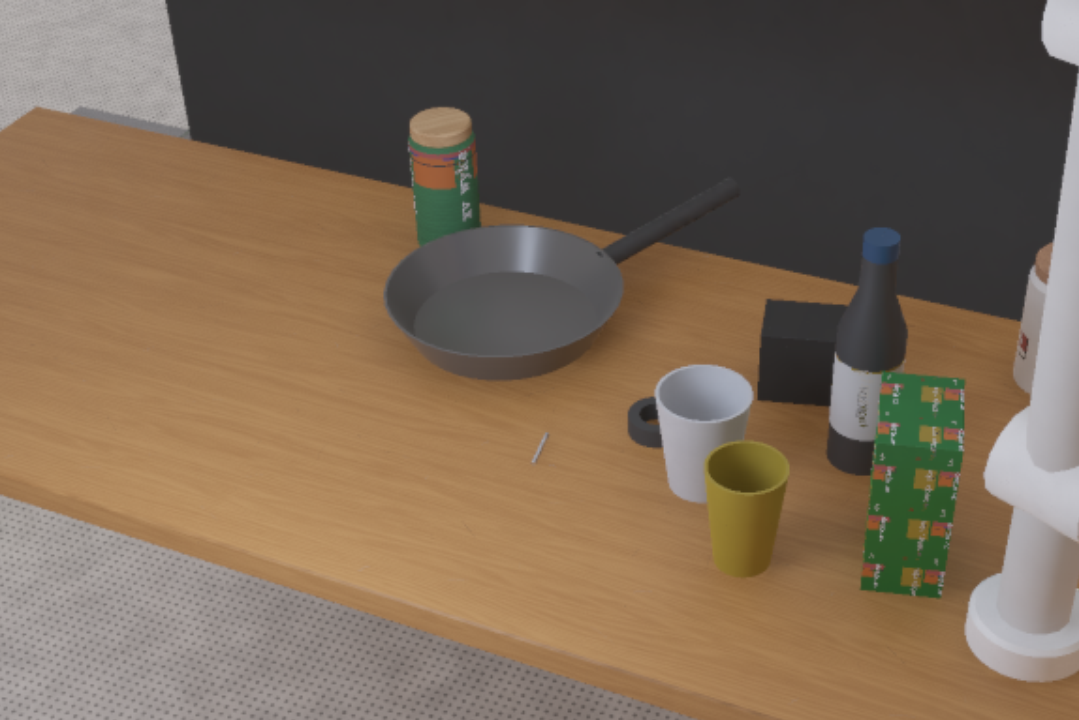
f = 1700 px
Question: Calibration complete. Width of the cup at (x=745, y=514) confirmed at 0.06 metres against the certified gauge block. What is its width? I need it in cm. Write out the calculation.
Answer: True size ≈ 6.0 cm (given)
Answer: 6.0 cm
